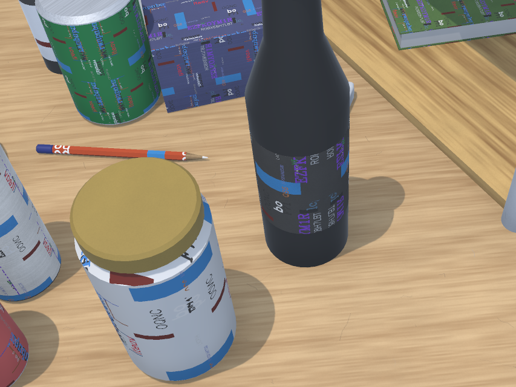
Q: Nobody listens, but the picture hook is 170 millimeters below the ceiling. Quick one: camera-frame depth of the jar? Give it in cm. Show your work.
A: Physical span: about 6.9 cm
Edges: (100, 298), (216, 238)
Apparent span = sqrt((216 - 100)^2 + (298 - 238)^2) = 131 px
Focal length: about 710 px
Distance = focal length * physical span / apparent span = 710 * 6.9 / 131 = 37.4 cm
